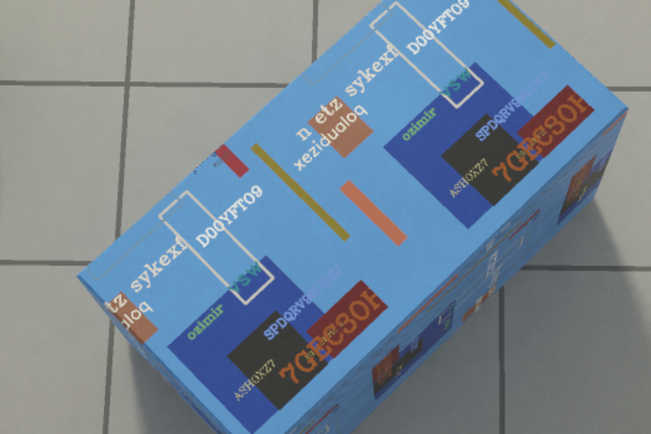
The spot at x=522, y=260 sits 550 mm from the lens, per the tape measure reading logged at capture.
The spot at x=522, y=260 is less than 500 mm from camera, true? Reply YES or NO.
NO

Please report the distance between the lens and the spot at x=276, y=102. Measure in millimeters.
About 486 mm

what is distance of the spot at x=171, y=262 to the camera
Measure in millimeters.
About 472 mm

